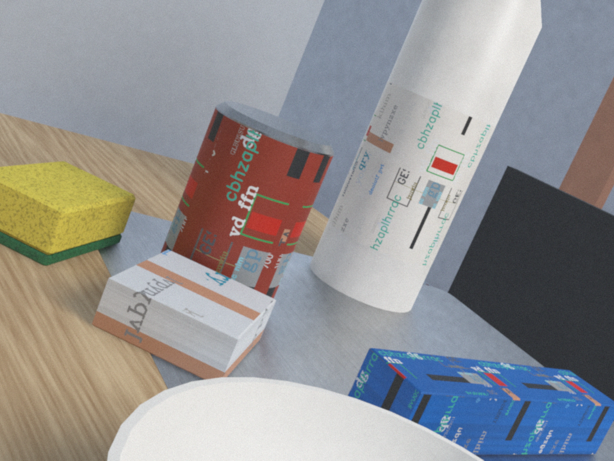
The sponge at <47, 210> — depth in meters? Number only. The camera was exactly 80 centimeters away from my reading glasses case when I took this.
0.411
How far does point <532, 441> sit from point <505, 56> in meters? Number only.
0.265
